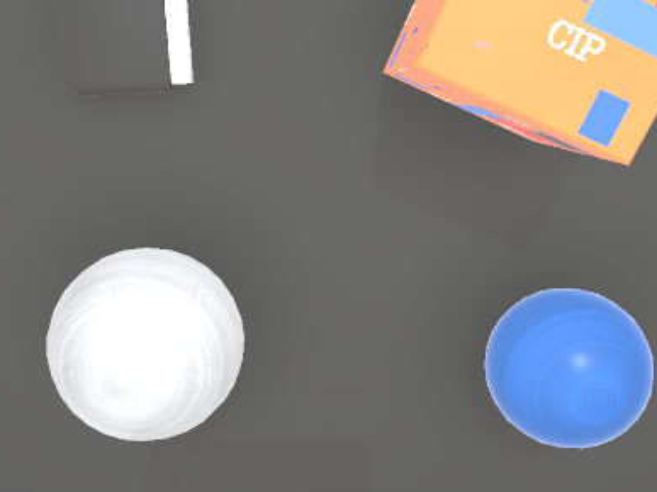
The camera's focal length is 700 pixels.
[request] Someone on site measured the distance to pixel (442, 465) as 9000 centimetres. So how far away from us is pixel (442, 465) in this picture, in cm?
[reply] Roughly 29.2 centimetres. The 9000 centimetres figure must have the wrong number or unit.
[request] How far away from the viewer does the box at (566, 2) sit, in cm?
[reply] Roughly 17.3 centimetres.
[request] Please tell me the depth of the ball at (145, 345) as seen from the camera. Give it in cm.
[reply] Roughly 20.9 centimetres.
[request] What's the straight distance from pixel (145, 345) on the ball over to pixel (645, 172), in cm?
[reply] Roughly 19.3 centimetres.
